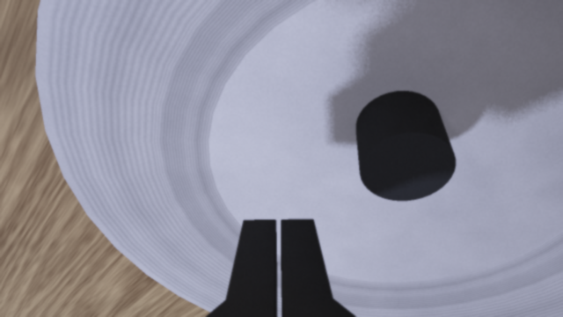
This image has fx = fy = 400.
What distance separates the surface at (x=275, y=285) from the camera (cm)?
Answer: 8.8 centimeters
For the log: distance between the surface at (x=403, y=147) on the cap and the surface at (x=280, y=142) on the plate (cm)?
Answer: 4.6 centimeters
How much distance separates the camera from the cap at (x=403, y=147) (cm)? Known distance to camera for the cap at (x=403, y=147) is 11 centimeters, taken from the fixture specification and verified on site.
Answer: 11 centimeters
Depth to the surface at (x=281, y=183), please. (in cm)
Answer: 15.3 centimeters
